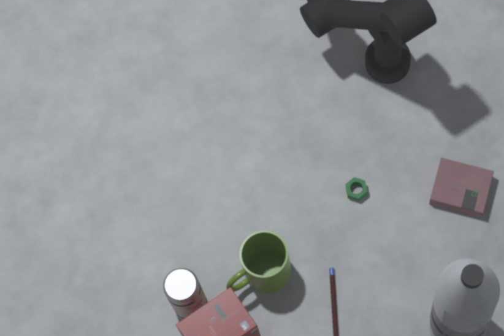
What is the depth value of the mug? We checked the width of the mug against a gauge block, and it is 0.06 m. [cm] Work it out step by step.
True size = 6.0 cm (your figure)
Edge pixels: (239, 256), (290, 276)
Size in pixels = sqrt((290 - 239)**2 + (276 - 256)**2) = 55 px
Focal length ~ 1330 px
Distance = focal length * true size / size in pixels = 1330 * 6.0 / 55 = 145.1 cm
